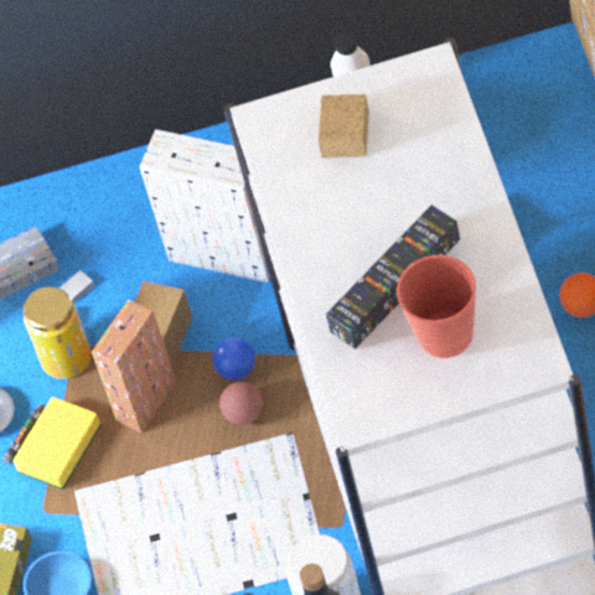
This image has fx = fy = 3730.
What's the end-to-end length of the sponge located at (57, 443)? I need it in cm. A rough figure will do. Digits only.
11
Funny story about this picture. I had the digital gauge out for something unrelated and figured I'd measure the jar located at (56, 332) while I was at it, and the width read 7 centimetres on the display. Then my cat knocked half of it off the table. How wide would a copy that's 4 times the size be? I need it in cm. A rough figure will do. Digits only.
28
